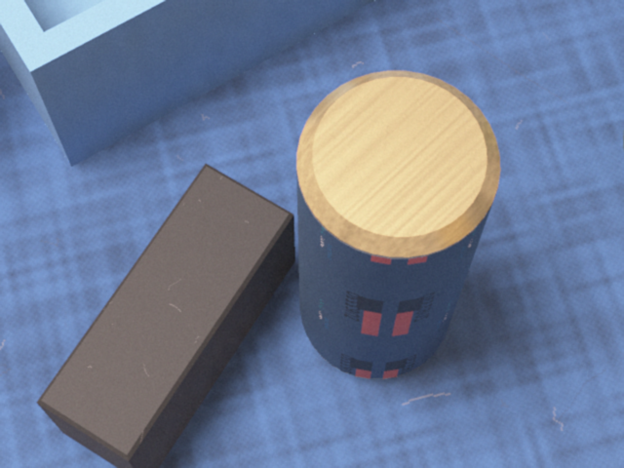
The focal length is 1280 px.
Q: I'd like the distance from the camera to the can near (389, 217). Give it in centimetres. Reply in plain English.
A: I'd estimate 32.3 centimeters.
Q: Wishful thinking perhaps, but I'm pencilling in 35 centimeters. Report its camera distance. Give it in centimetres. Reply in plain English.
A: 32.3 centimeters.
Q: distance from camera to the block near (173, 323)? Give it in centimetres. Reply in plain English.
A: Estimated at 40.3 centimeters.
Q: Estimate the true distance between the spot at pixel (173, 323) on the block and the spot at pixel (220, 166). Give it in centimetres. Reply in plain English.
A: About 9 centimeters apart.
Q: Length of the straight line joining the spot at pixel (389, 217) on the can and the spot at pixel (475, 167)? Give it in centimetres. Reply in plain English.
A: Roughly 2.6 centimeters in a straight line.
